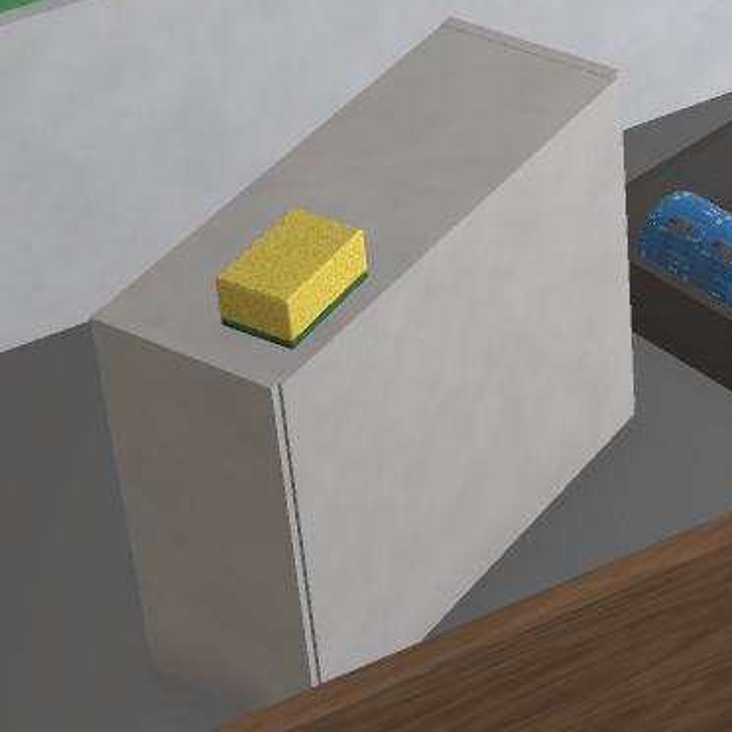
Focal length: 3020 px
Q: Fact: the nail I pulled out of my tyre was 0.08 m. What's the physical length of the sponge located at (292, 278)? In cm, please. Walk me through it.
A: Distance from the camera ≈ 203.2 cm
Opposite edges: (240, 329), (344, 225)
Size in the image = √((344 − 240)² + (329 − 225)²) = 147 px
Real size = distance from the camera × size in the image / focal length = 203.2 × 147 / 3020 = 9.9 cm
